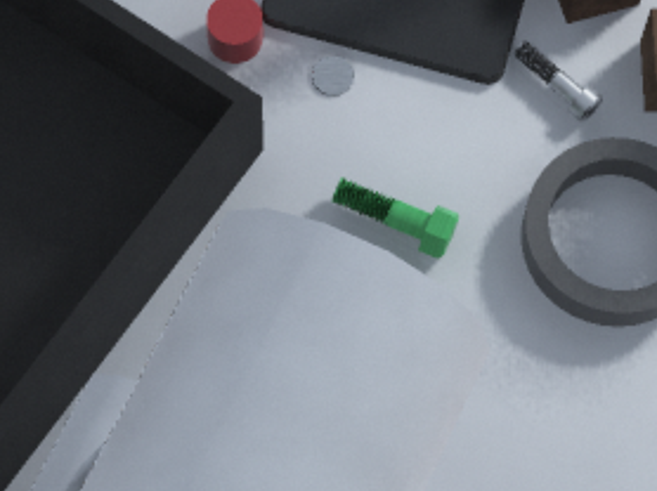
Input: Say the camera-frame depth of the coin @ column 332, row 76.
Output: Roughly 1402mm.
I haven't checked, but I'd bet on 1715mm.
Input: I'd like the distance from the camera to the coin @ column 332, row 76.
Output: Roughly 1402mm.
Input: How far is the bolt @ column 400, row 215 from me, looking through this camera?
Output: Roughly 1355mm.
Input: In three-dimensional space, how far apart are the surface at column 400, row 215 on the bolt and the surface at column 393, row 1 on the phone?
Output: Roughly 135mm.
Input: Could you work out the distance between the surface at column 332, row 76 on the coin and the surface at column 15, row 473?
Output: Roughly 285mm.
